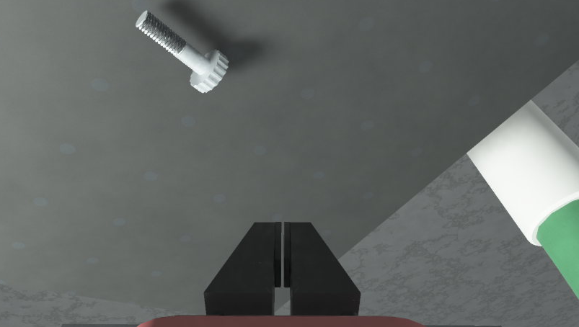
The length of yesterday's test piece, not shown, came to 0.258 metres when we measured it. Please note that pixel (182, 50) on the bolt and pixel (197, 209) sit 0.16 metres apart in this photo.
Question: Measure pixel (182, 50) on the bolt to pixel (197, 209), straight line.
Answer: 0.16 metres

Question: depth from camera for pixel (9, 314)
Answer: about 2.071 metres

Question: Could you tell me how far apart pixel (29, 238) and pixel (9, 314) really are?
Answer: about 2.179 metres

